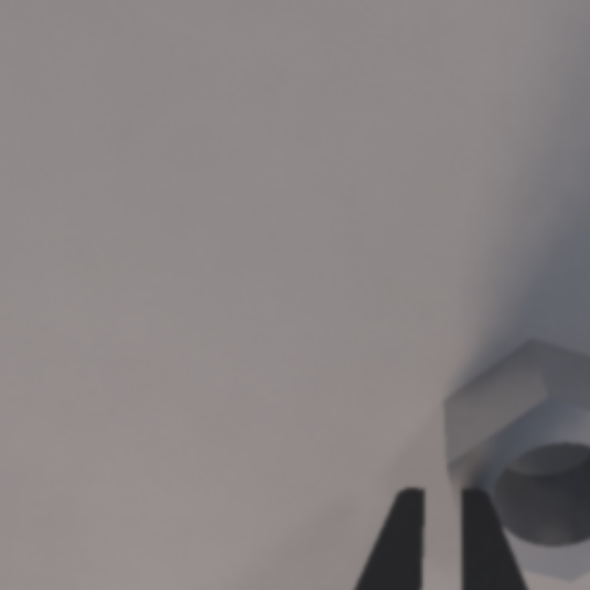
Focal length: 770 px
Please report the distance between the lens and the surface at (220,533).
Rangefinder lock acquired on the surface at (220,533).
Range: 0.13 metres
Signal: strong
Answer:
0.13 metres
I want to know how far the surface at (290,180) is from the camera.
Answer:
0.1 metres
